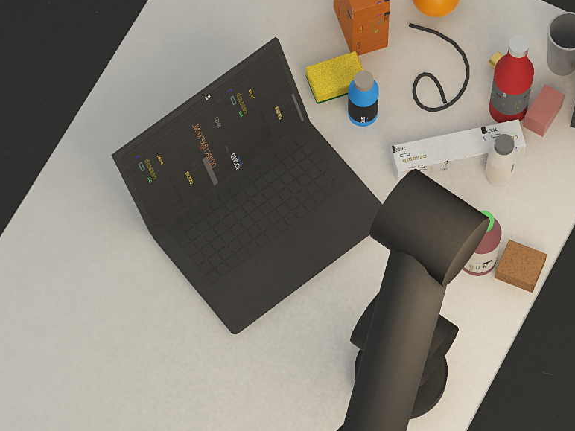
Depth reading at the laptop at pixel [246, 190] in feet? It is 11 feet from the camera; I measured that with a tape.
11
